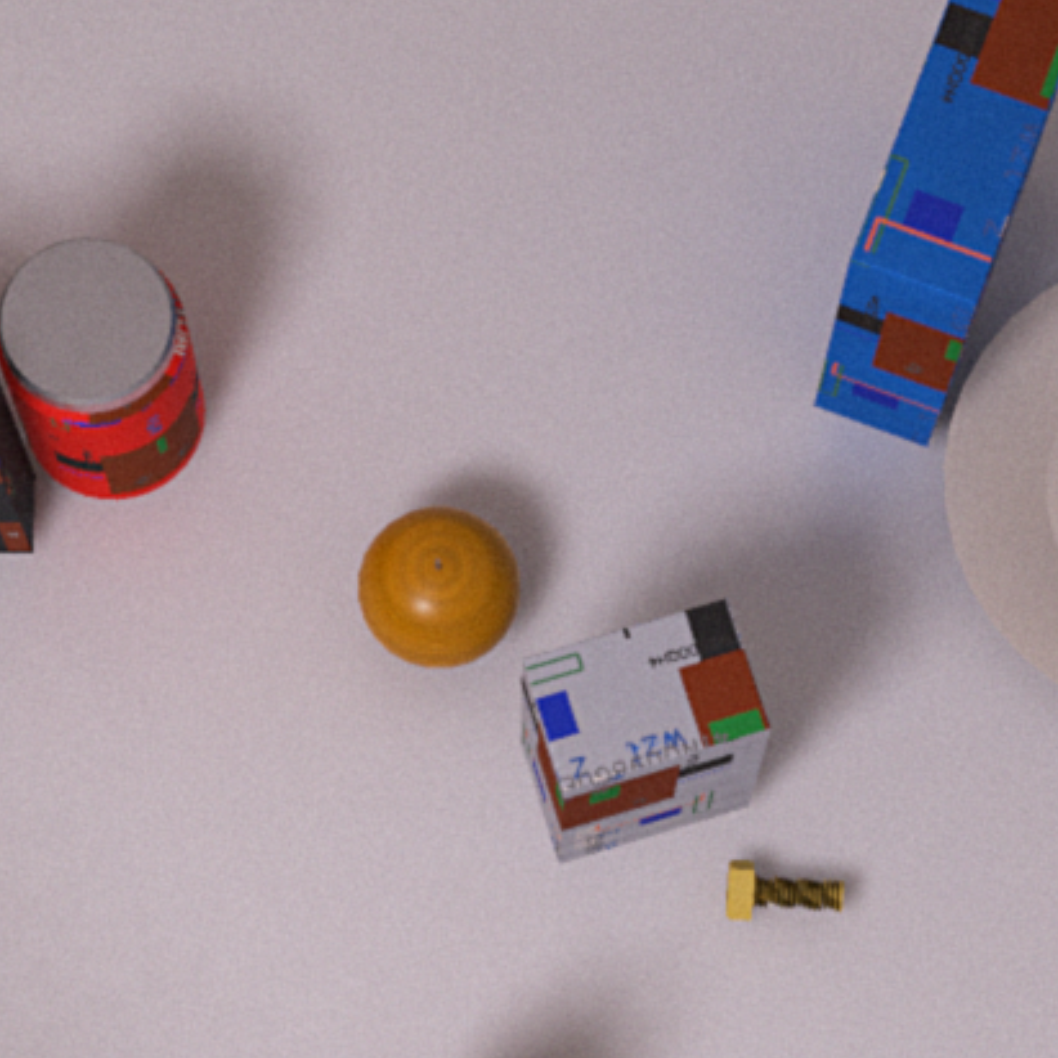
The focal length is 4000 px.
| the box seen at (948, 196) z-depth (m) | 1.76 |
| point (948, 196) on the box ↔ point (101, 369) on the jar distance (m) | 0.38 |
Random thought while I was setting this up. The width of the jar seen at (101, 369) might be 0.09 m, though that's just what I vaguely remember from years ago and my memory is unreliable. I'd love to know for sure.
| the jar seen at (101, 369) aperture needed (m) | 0.08 |
